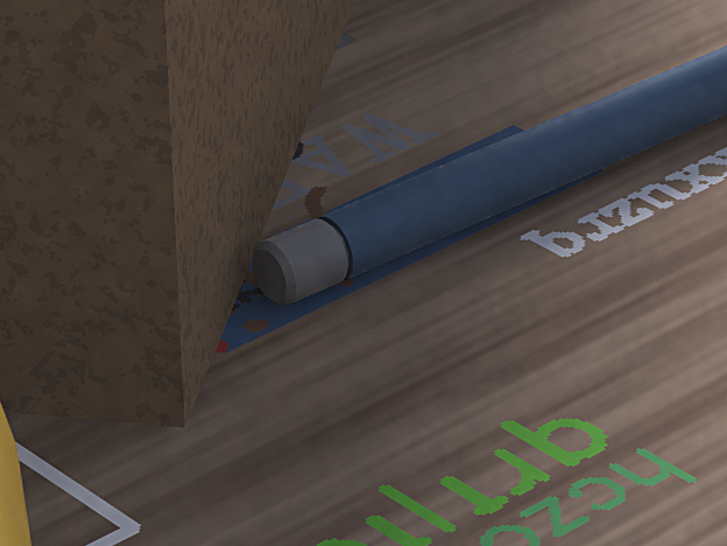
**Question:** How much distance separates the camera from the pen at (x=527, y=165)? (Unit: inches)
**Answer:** 22.9 inches

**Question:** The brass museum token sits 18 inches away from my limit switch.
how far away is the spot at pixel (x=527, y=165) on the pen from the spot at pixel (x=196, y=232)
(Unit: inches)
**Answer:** 2.7 inches

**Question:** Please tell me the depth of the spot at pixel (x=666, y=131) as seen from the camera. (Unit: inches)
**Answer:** 23.5 inches

